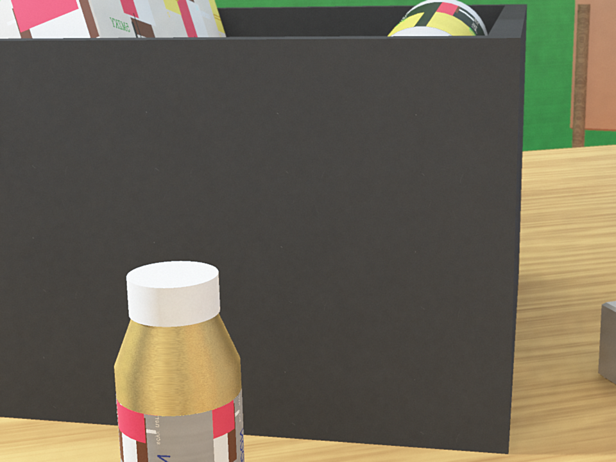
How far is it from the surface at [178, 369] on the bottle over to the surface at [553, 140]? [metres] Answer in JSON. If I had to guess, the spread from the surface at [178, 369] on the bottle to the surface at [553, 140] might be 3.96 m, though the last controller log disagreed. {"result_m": 3.76}
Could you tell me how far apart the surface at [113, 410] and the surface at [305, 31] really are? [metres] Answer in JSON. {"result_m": 0.29}
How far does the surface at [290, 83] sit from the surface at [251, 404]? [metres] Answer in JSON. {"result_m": 0.14}
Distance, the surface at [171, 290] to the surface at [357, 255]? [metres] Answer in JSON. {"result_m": 0.11}
